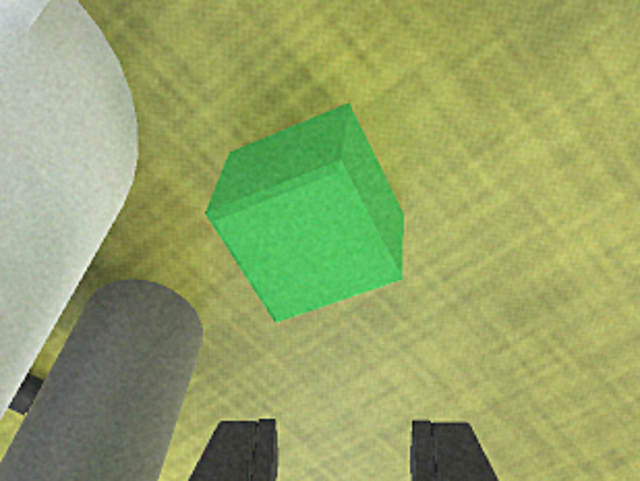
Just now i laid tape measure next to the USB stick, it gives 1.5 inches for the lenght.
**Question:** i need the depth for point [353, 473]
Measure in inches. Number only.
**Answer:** 7.7

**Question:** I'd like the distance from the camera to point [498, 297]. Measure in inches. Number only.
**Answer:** 6.4

